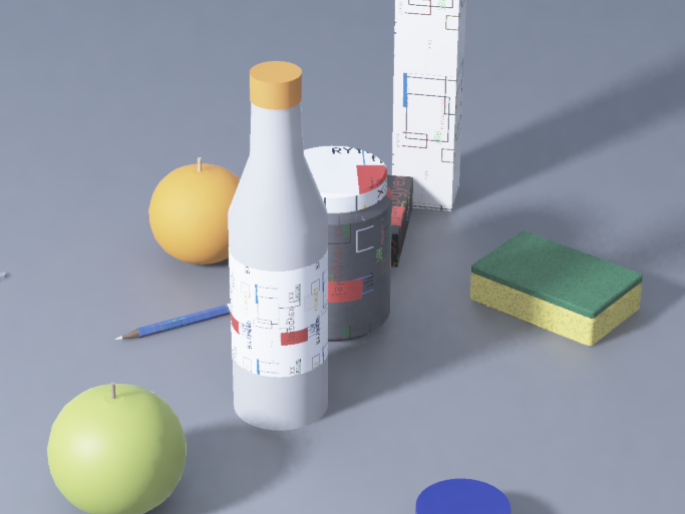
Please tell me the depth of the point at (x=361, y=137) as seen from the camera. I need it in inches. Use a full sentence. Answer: The scene depth at the point at (x=361, y=137) is 62.6 inches.
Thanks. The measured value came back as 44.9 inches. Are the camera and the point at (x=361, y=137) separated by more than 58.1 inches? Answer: no
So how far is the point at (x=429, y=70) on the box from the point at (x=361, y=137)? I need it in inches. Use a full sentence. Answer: The Euclidean distance from the point at (x=429, y=70) on the box to the point at (x=361, y=137) measures 4.9 inches.
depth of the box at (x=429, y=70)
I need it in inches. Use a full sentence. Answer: The box at (x=429, y=70) sits 40.3 inches from the camera.
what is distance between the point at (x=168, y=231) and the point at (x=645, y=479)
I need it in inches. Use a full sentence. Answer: Between the point at (x=168, y=231) and the point at (x=645, y=479), the distance is 11 inches.
